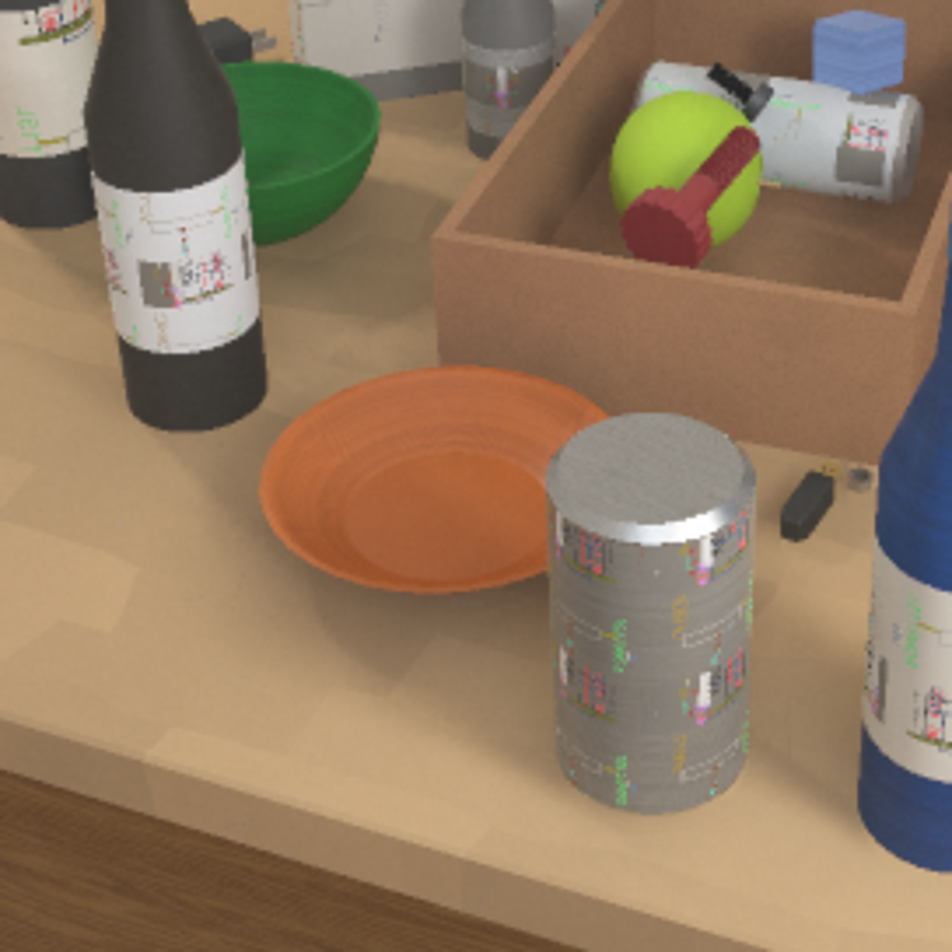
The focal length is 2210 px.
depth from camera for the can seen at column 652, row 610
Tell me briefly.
Close to 680 mm.
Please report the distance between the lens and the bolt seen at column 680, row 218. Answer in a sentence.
It's 918 mm away.
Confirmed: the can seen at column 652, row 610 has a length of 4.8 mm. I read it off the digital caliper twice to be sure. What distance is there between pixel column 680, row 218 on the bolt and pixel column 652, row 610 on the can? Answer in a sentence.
They're about 269 mm apart.
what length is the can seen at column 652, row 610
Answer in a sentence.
Roughly 132 mm. The 4.8 mm figure must have the wrong number or unit.
